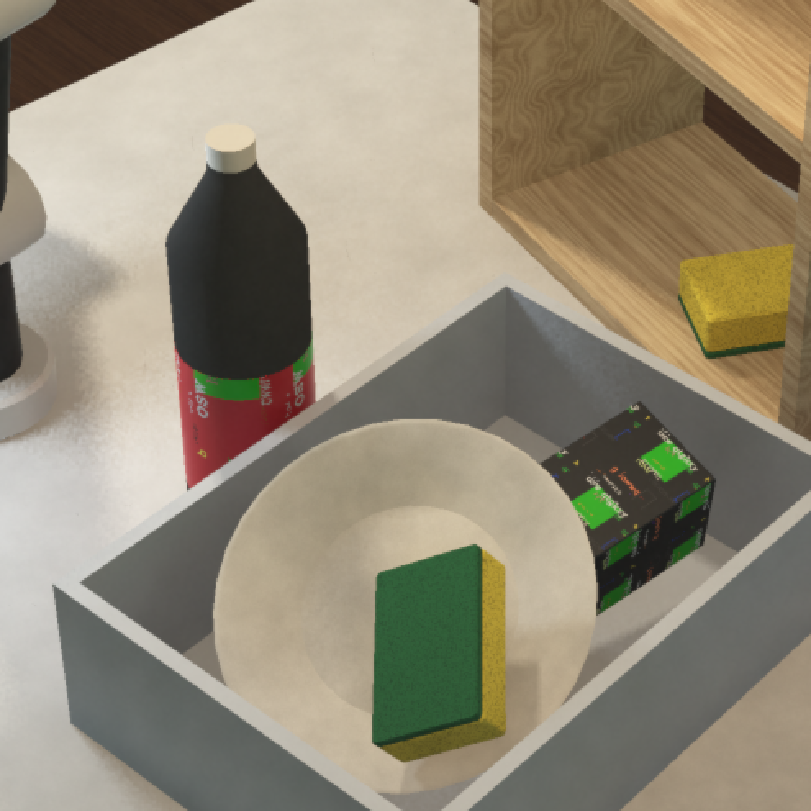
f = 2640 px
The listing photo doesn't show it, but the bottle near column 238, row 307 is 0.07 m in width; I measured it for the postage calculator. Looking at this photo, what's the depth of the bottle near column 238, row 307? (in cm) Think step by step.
Real span = 7.0 cm (as stated)
Edge pixels: (172, 309), (309, 297)
Span in the image = sqrt((309 - 172)^2 + (309 - 297)^2) = 138 px
Distance from the camera = focal length * real span / span in the image = 2640 * 7.0 / 138 = 133.9 cm
